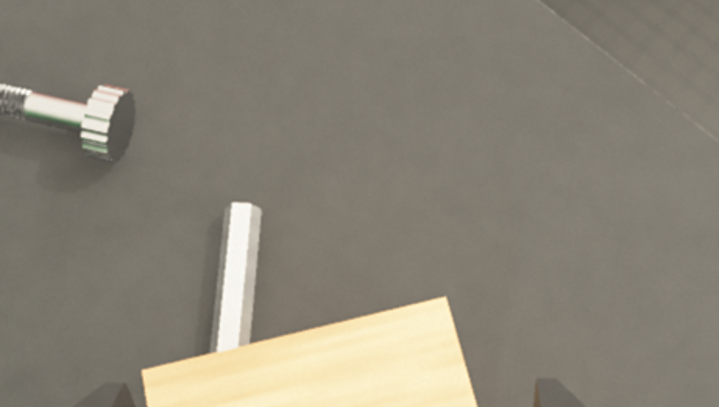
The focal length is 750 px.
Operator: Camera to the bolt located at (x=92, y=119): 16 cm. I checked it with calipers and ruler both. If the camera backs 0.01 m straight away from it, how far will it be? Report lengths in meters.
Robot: 0.17 m
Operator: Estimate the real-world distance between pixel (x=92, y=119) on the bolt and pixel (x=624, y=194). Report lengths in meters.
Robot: 0.121 m
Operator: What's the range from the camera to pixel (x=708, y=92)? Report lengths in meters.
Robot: 1.234 m
